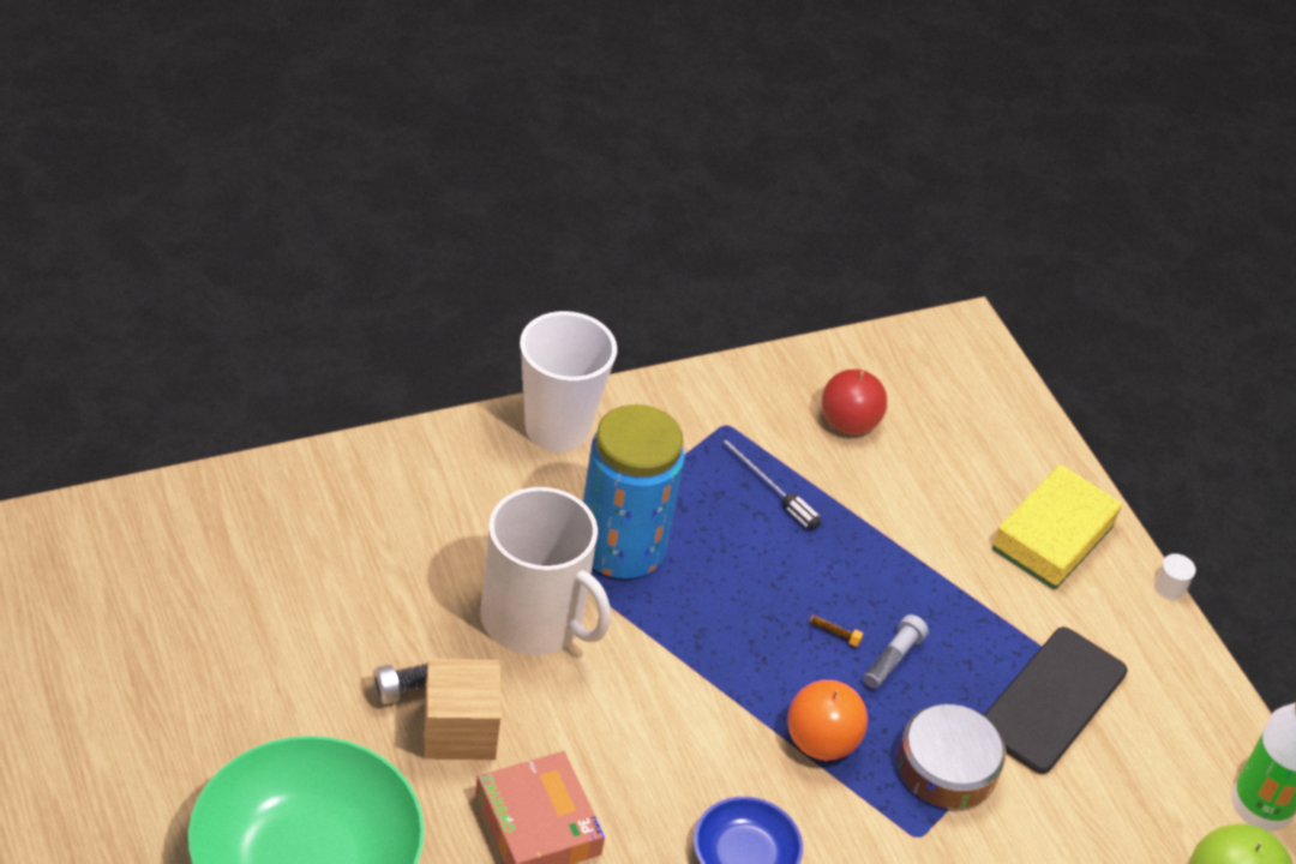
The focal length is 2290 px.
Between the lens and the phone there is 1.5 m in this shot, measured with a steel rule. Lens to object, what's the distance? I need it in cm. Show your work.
Depth ~ 150.0 cm (from the question)
Answer: 150.0 cm
